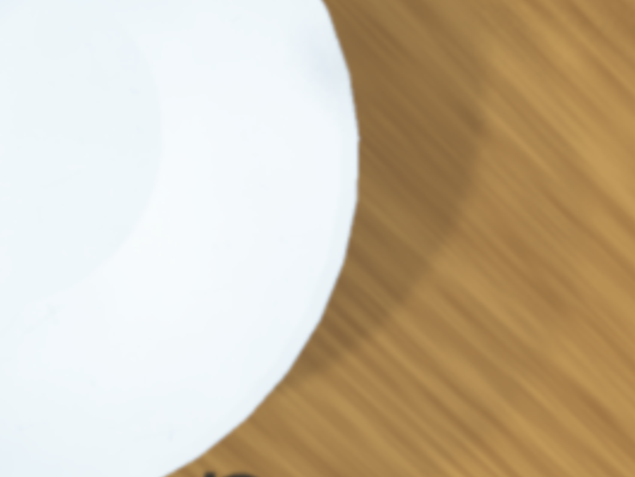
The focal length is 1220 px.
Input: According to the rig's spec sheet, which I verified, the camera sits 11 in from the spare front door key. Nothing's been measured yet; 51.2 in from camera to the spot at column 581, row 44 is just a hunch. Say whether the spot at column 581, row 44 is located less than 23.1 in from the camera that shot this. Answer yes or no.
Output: Yes
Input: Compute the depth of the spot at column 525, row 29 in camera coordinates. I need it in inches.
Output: 10.4 in
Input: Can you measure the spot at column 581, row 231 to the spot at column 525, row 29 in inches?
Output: 1.8 in
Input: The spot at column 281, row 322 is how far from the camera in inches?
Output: 9.3 in
